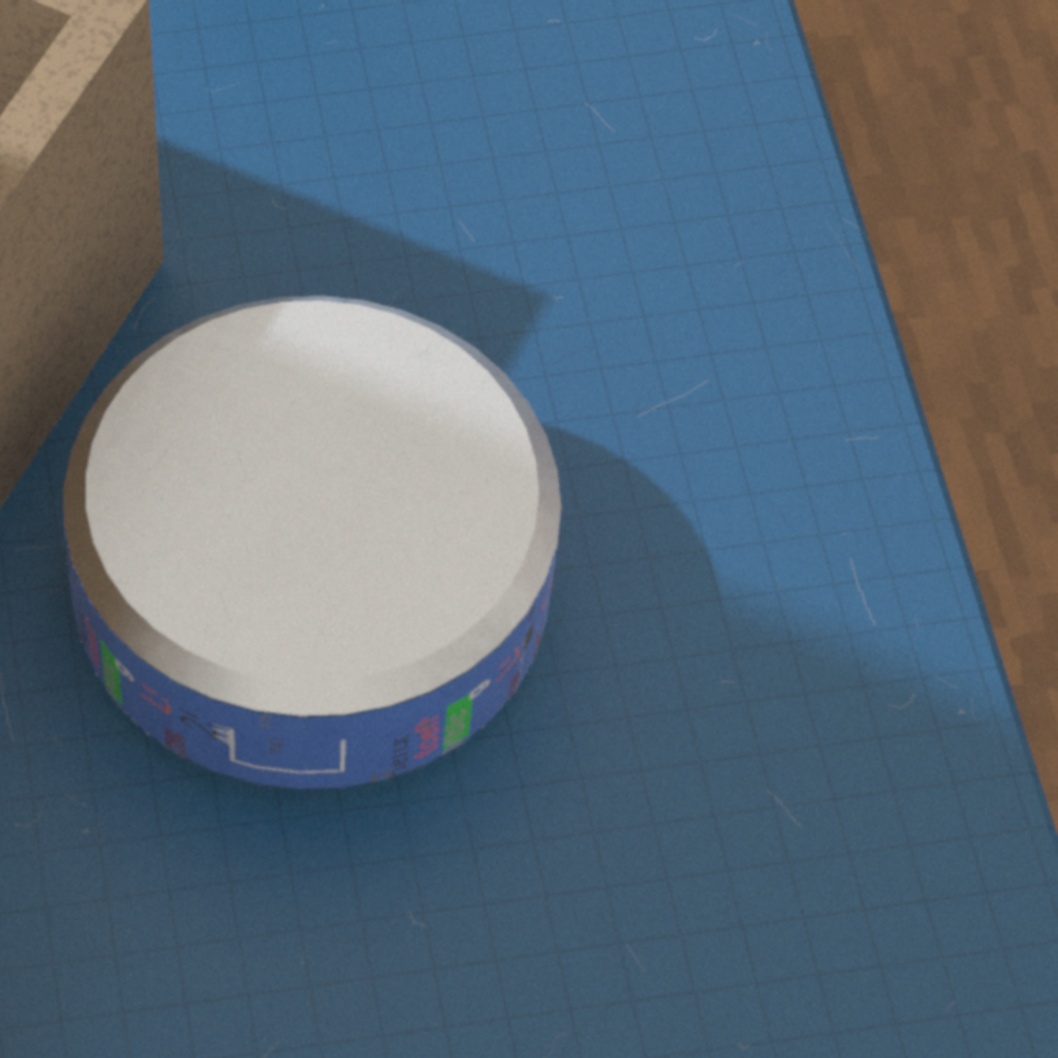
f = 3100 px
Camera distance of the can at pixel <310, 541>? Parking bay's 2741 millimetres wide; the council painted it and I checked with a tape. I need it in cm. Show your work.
Actual span: about 8.3 cm
Opposite edges: (66, 542), (557, 542)
Span in pixels = 557 - 66 = 491 px
Depth = focal length * actual span / span in pixels = 3100 * 8.3 / 491 = 52.4 cm
